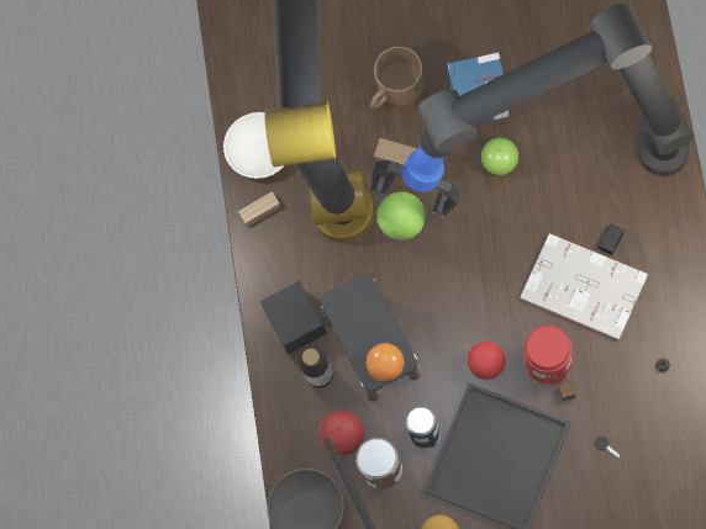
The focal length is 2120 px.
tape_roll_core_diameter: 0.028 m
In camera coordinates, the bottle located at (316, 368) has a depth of 3.8 m.
